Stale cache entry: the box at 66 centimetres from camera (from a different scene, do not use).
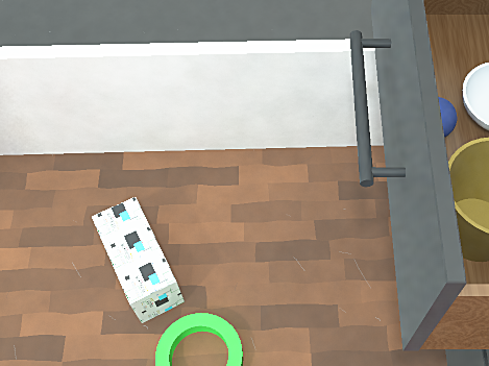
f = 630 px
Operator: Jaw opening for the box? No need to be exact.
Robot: In reality, the box is 6 centimetres wide.
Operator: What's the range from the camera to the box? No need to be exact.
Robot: The camera is separated from the box by 81 centimetres.
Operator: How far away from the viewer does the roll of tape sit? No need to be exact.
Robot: In camera coordinates, the roll of tape has a depth of 81 centimetres.
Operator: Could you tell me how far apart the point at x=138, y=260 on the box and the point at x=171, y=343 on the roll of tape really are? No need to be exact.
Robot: The point at x=138, y=260 on the box and the point at x=171, y=343 on the roll of tape are 12 centimetres apart.
